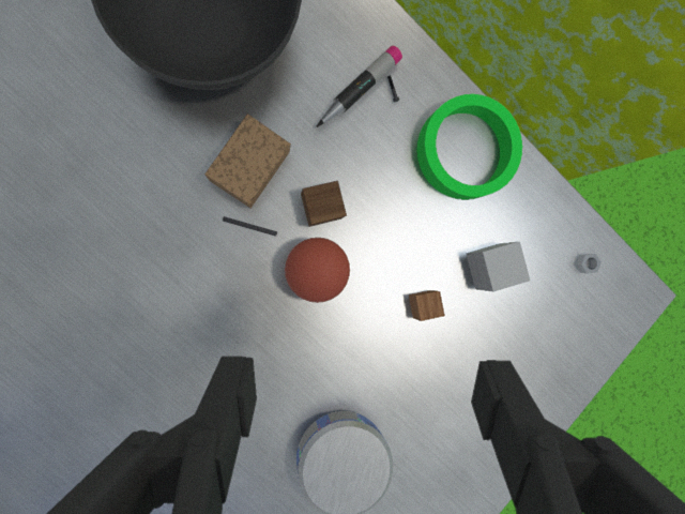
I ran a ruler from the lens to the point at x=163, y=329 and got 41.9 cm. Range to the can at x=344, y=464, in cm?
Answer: 40.6 cm.
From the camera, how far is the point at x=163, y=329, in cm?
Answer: The depth is 41.9 cm.
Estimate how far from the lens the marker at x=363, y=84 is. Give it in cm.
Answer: It's 43.4 cm away.
